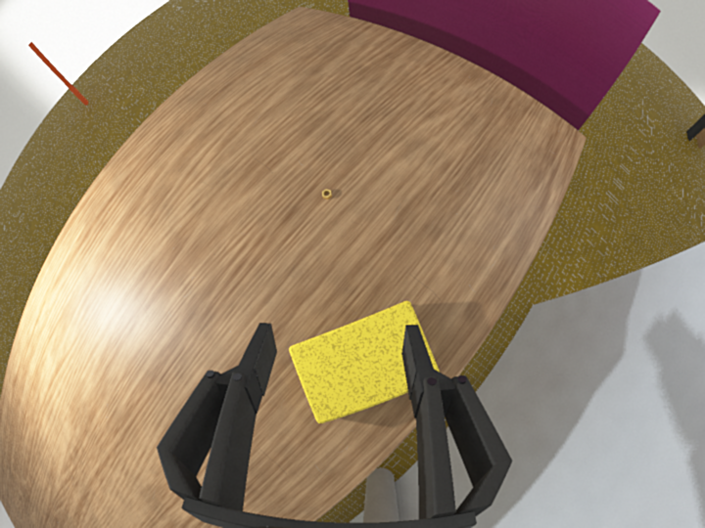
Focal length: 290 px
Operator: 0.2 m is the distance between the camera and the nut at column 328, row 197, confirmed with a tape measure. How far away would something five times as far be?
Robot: 1 m
